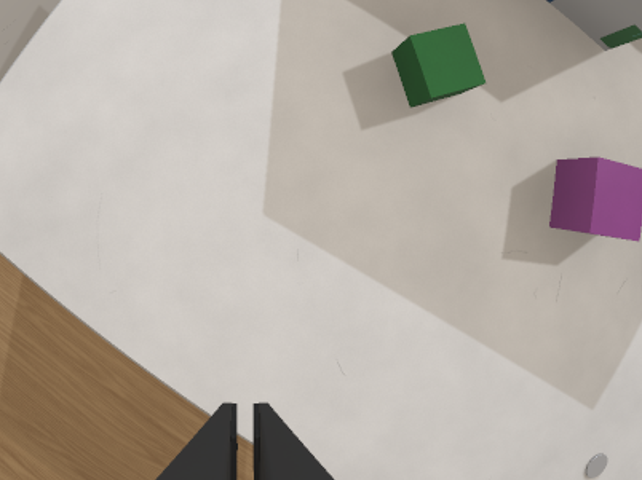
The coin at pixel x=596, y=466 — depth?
roughly 28.2 centimeters
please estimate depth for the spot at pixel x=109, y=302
roughly 22.7 centimeters
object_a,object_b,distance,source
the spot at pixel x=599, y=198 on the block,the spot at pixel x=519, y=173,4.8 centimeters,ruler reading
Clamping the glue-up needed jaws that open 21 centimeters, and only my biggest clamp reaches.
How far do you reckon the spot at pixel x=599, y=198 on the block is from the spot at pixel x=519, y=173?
4.8 centimeters
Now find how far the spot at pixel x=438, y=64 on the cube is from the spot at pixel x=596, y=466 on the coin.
roughly 28.3 centimeters
